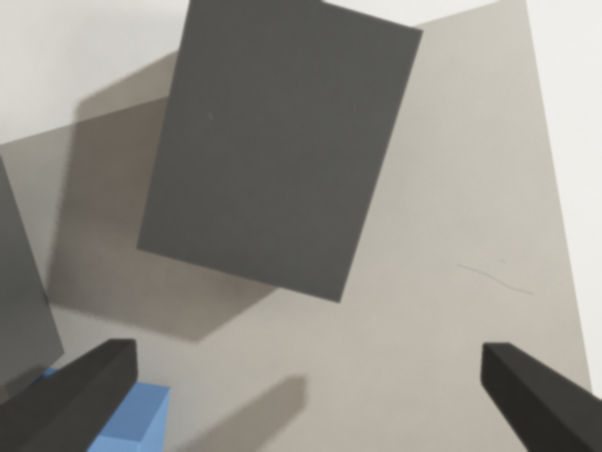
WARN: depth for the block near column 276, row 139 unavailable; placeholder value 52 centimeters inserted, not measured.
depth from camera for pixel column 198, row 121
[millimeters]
112

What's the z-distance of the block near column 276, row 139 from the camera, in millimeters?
113

